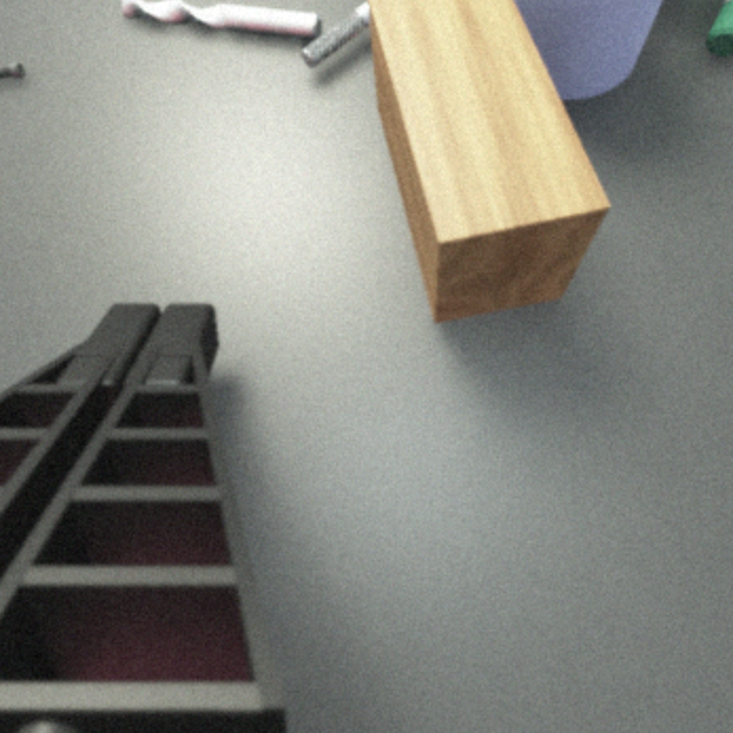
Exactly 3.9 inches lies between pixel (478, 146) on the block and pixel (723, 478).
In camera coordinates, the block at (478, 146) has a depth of 5 inches.
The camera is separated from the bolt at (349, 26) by 7.6 inches.
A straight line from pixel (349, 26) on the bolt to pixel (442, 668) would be 7.9 inches long.
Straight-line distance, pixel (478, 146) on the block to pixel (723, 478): 3.9 inches.
